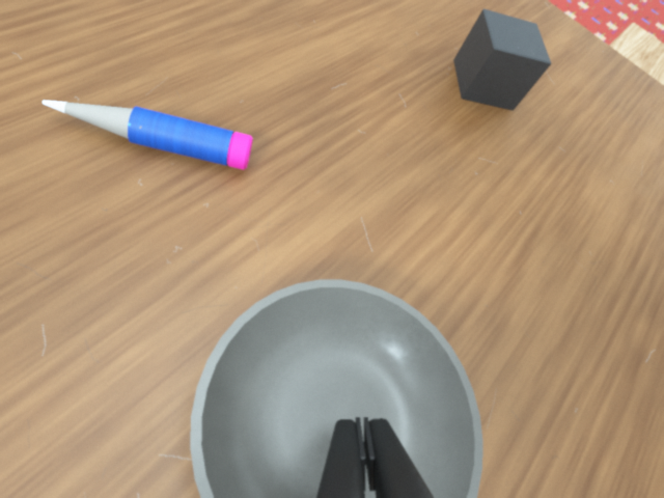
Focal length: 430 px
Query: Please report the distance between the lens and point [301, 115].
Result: 22 cm
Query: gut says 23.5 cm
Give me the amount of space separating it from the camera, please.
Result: 22 cm
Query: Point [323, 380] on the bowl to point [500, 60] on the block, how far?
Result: 19.8 cm
